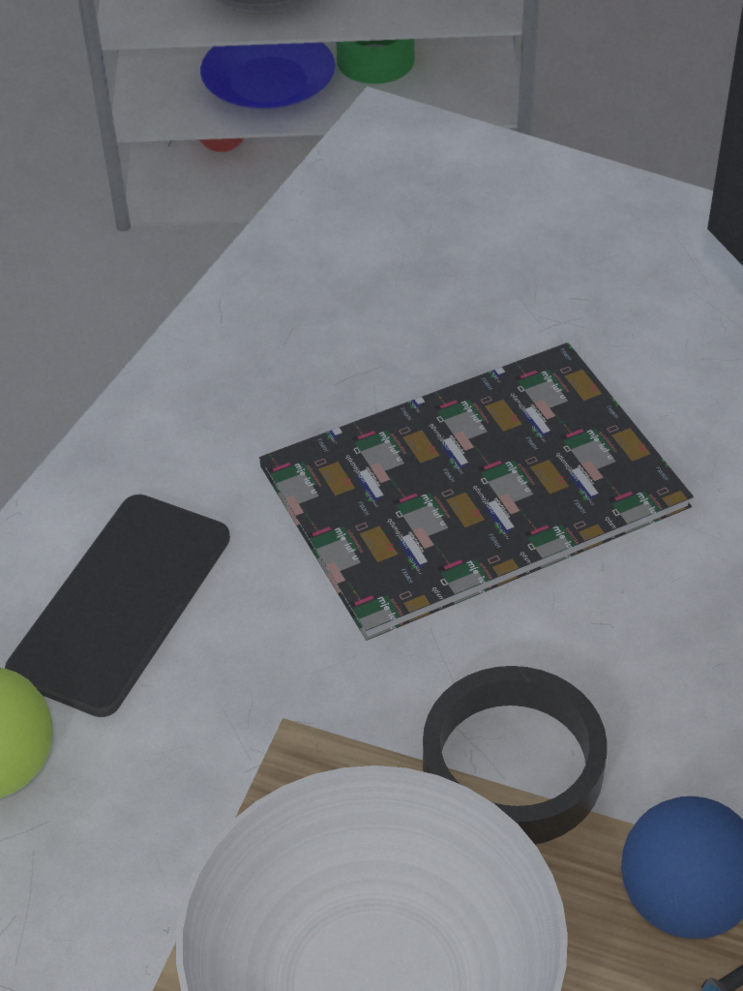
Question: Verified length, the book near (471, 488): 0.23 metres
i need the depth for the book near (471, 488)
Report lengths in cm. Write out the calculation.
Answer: Physical size ≈ 23.0 cm (given)
Edge pixels: (311, 549), (629, 418)
Apparent size = √((629 − 311)² + (549 − 418)²) = 344 px
Focal length ≈ 1760 px
Depth = focal length × physical size ÷ apparent size = 1760 × 23.0 ÷ 344 = 117.7 cm
